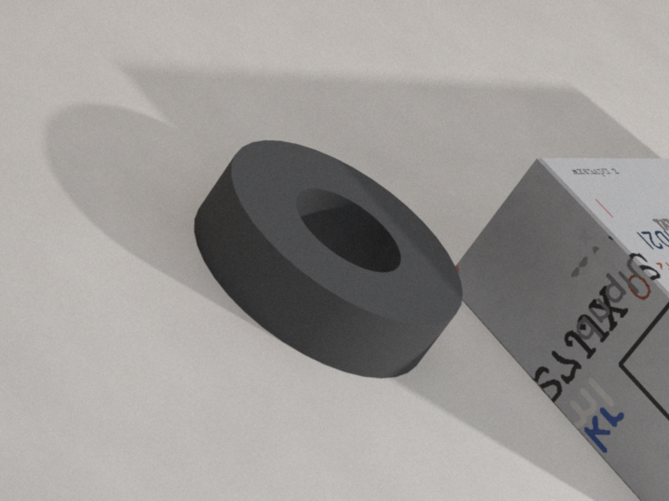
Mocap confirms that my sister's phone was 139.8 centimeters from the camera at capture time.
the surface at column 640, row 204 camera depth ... 62.6 centimeters
